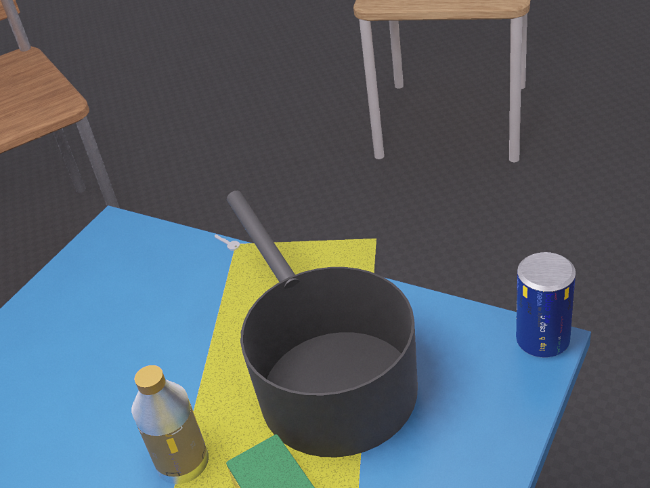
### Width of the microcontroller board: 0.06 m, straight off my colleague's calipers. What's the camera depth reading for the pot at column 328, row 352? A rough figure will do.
The depth is 1.11 m.

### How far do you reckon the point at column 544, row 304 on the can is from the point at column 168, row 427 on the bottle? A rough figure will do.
Roughly 0.44 m in a straight line.

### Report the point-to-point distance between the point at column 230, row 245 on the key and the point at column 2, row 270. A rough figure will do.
Looks like 1.25 m.

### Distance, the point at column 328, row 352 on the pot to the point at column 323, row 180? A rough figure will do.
The distance is about 1.37 m.

